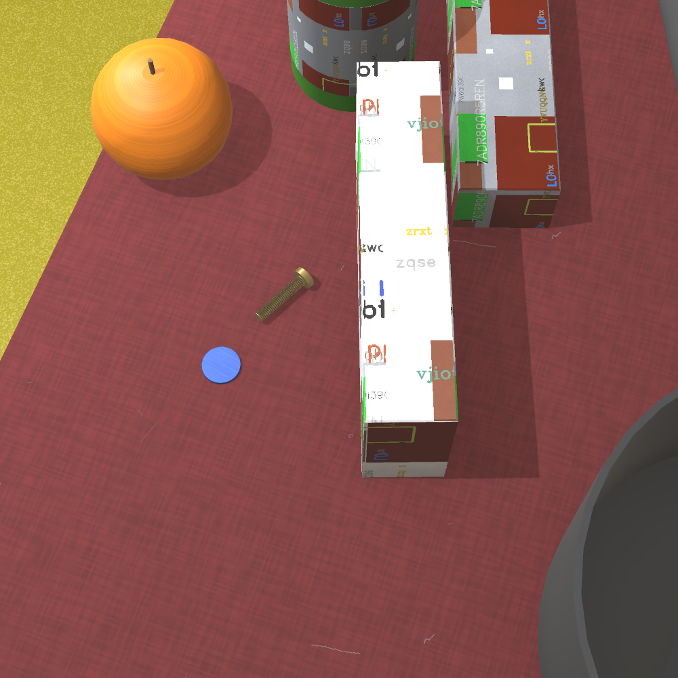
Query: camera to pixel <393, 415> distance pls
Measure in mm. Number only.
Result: 521
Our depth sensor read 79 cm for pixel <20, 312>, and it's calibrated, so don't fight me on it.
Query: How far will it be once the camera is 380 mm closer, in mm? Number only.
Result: 410
